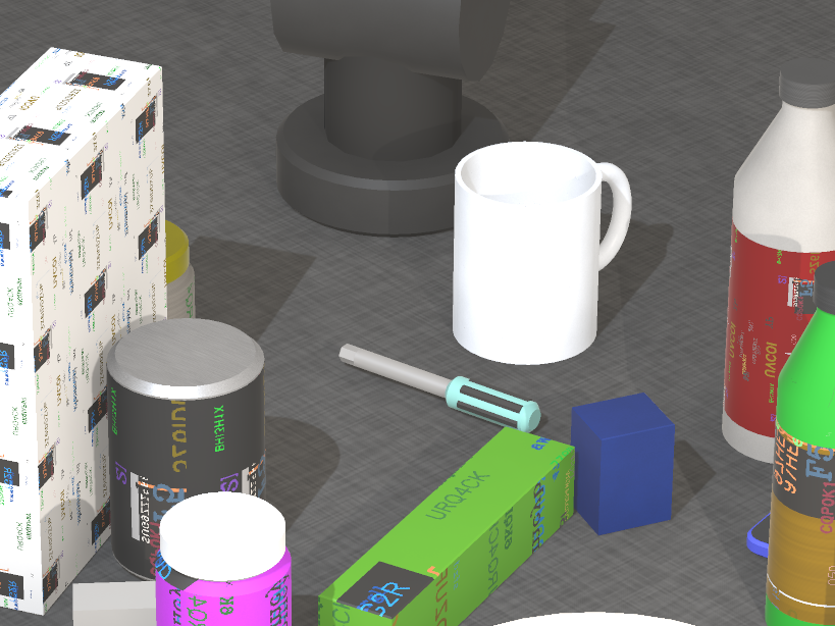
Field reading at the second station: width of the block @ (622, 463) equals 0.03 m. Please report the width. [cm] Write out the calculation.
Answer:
Physical size = 3.0 cm (your figure)
Answer: 3.0 cm
